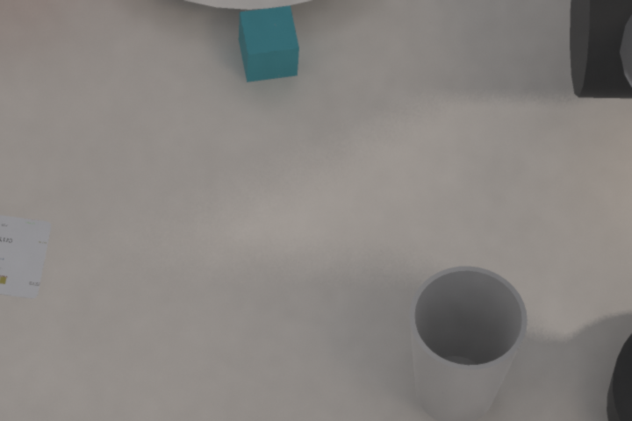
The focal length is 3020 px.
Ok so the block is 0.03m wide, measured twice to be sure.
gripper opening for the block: 0.03m
